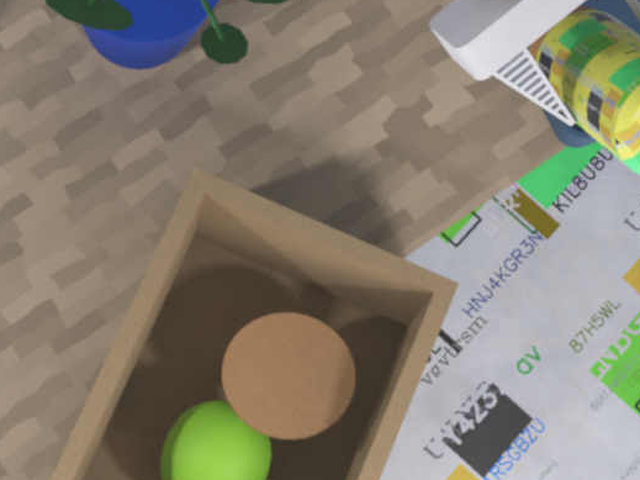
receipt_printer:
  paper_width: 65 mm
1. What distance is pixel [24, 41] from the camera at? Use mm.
1532 mm.
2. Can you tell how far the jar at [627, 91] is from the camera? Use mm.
1175 mm.
